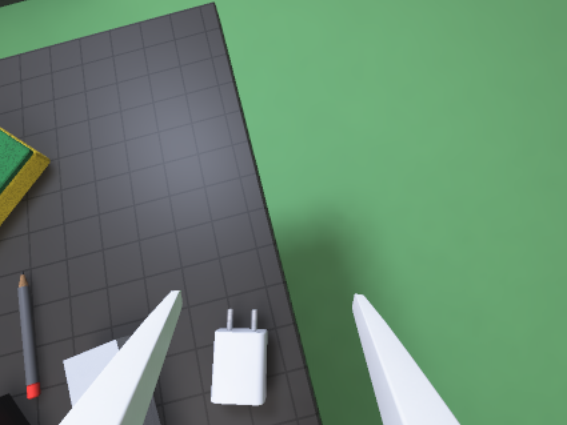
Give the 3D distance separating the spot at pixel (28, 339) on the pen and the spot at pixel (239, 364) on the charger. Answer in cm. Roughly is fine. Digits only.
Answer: 18
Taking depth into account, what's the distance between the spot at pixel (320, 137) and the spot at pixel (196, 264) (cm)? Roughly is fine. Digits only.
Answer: 75
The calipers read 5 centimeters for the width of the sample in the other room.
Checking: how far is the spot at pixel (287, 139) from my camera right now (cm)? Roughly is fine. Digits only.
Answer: 94
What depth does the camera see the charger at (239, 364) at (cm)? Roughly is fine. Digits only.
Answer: 22
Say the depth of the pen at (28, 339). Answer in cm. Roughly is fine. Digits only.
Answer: 25
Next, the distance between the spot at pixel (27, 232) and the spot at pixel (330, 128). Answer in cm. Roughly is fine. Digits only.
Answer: 81
